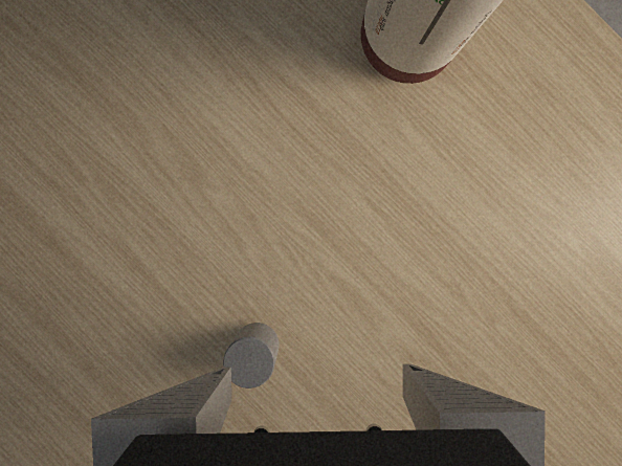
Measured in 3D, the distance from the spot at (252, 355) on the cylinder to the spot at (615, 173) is 27.8 cm.
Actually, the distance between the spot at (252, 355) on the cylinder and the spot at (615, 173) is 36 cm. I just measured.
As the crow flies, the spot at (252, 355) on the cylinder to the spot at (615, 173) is 36 cm.
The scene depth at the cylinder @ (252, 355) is 25.8 cm.
